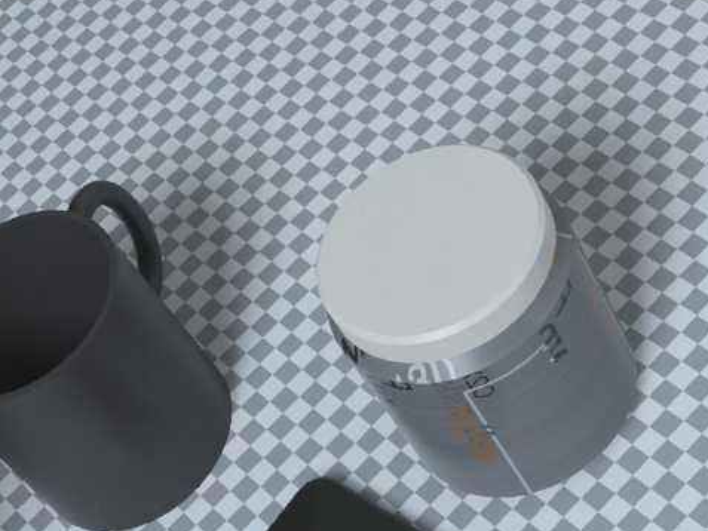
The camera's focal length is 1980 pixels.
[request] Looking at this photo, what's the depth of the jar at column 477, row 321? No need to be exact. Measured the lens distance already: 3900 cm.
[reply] Roughly 63 cm. The 3900 cm figure must have the wrong number or unit.
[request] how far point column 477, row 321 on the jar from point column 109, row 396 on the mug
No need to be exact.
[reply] 16 cm
